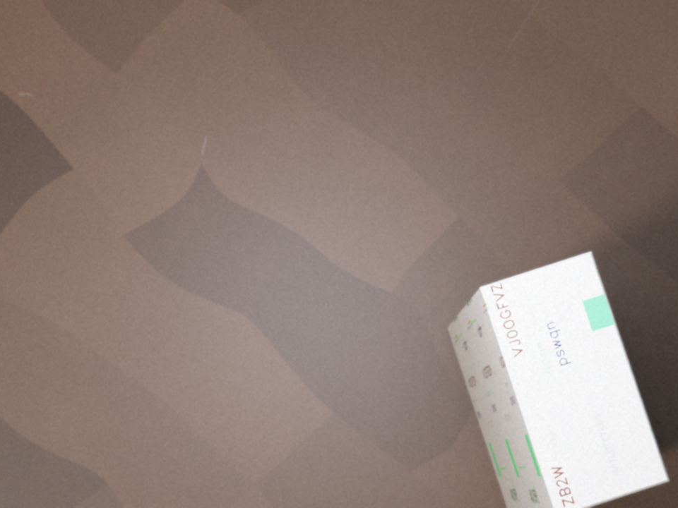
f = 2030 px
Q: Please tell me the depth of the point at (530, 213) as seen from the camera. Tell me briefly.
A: Roughly 90.3 cm from the viewpoint.
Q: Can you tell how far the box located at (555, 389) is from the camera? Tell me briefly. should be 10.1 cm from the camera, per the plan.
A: Around 70.5 cm.
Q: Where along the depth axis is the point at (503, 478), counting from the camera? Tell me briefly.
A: The camera is 86 cm from the point at (503, 478).
